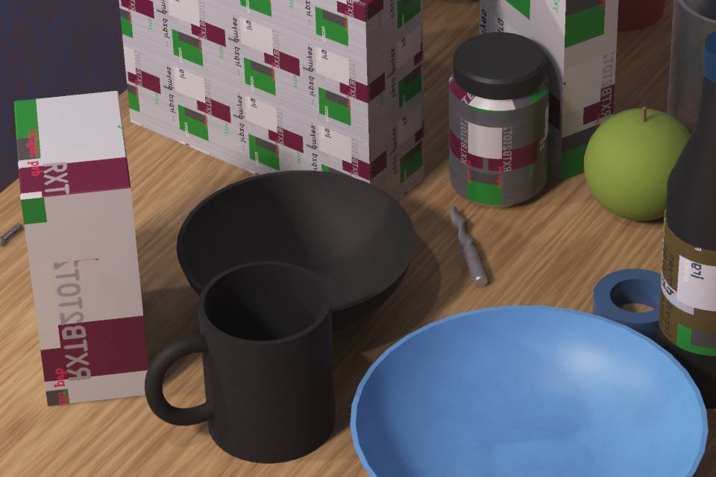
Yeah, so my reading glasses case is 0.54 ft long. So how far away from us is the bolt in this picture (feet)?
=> 5.3
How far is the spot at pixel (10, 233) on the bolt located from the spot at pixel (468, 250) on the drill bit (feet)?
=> 1
